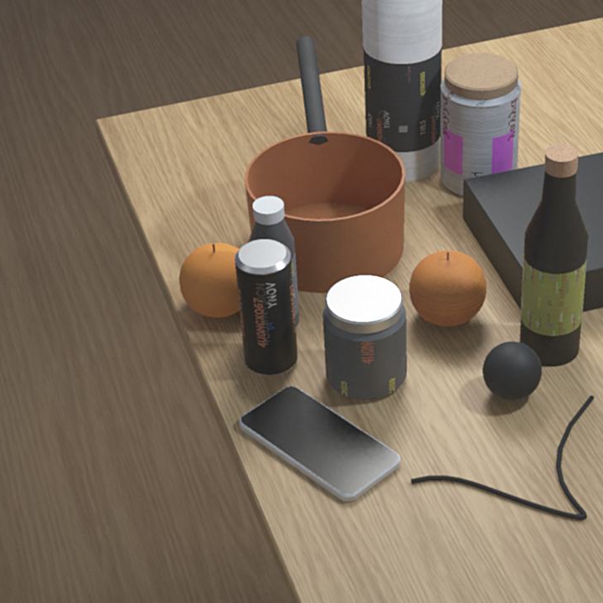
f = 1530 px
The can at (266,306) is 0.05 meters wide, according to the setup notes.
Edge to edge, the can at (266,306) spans 0.05 meters.
